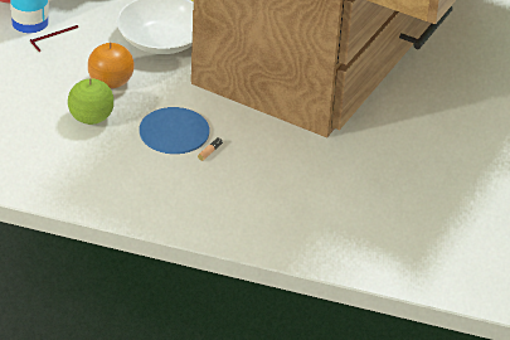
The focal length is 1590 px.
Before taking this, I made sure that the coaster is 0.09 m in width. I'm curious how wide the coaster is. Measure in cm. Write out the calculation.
Real size = 9.0 cm, as given
Answer: 9.0 cm
